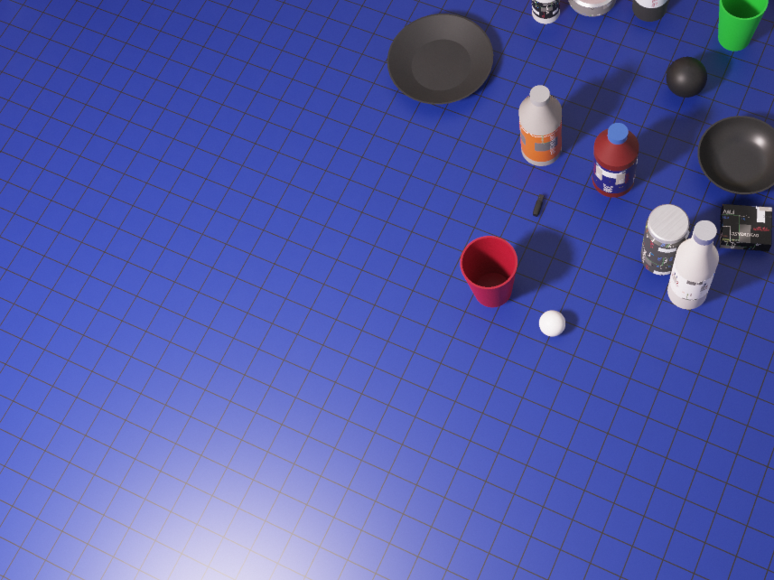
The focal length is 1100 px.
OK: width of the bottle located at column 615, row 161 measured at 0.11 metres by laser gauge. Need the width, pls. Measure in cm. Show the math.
Real size ≈ 11.0 cm (from the question)
So the width is 11.0 cm.
